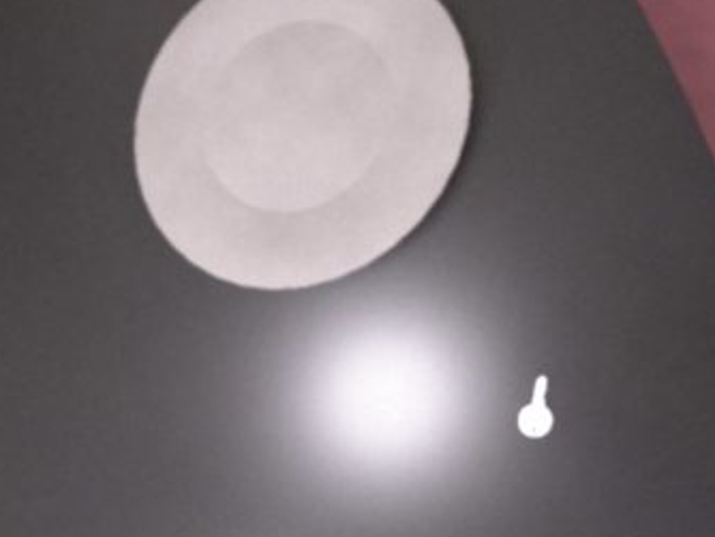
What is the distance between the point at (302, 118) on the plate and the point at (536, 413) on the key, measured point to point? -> ~25.5 centimetres
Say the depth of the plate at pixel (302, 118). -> ~40.7 centimetres
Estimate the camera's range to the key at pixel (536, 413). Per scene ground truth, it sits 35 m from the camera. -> 35 m can't be right. It looks like about 35.2 centimetres.
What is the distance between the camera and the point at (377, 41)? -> ~39.5 centimetres
